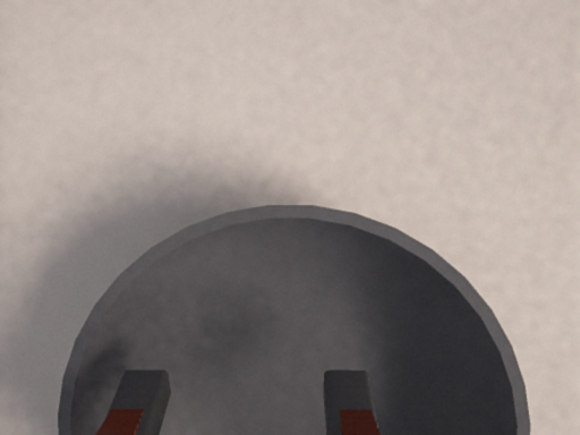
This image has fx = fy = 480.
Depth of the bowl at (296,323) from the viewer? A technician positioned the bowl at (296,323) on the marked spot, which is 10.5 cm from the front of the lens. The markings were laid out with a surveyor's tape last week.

The depth is 10.5 cm.

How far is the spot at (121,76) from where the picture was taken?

The depth is 10.4 cm.

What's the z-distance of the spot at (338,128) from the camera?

The camera is 10.4 cm from the spot at (338,128).

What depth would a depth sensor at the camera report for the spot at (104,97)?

It's 10.5 cm away.

